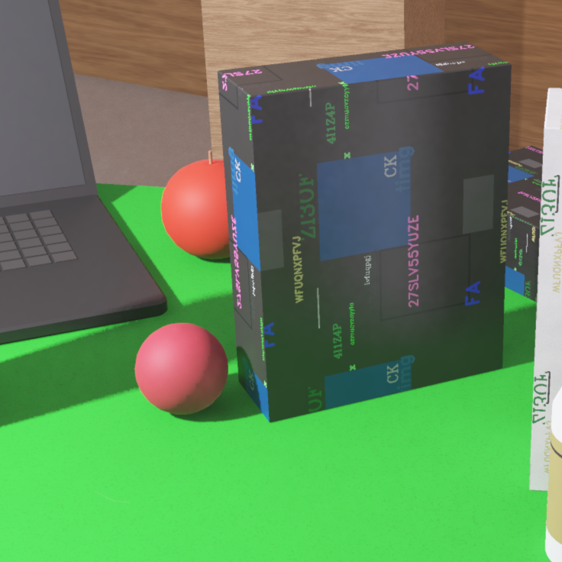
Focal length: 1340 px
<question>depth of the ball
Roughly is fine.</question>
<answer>Around 81 cm.</answer>
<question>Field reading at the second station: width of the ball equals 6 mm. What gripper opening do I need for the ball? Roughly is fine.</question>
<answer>Roughly 6 cm. The 6 mm figure must have the wrong number or unit.</answer>
